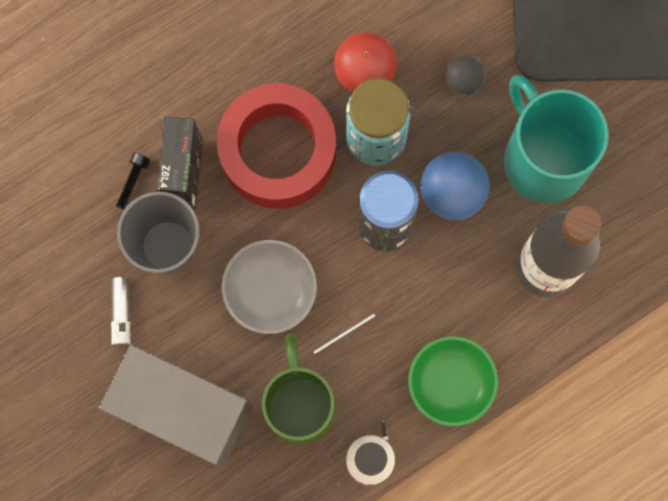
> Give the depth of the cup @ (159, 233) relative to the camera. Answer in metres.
Roughly 1.47 metres.
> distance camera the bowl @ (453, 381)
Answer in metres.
Roughly 1.44 metres.
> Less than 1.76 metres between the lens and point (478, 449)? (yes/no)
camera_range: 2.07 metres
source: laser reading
No.
